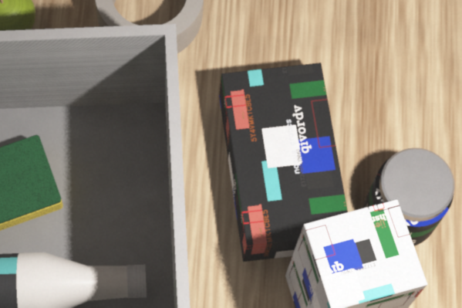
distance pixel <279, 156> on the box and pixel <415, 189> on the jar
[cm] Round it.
13 centimeters

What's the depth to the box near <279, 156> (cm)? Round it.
121 centimeters

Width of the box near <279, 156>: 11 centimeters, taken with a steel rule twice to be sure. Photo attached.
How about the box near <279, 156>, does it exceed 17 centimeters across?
no

